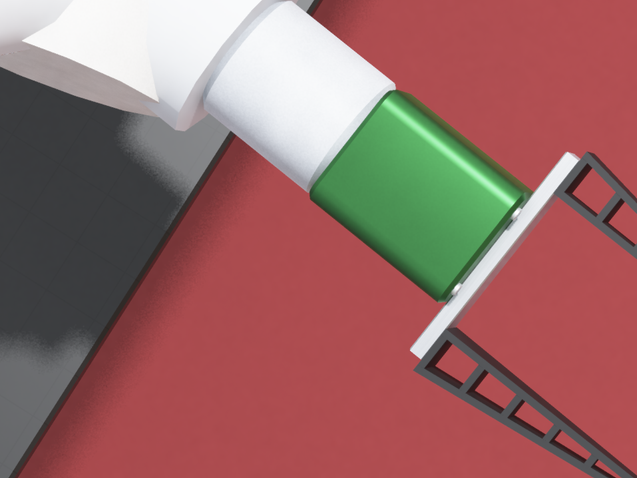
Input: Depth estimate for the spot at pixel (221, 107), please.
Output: 1.31 m.
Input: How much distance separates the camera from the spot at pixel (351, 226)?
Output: 1.3 m.
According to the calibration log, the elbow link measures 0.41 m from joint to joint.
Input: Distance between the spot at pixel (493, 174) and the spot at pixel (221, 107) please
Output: 0.1 m.
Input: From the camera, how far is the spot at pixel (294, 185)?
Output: 2.17 m.
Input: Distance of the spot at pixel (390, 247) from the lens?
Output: 1.29 m.
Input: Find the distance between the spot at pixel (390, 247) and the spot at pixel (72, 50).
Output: 0.13 m.
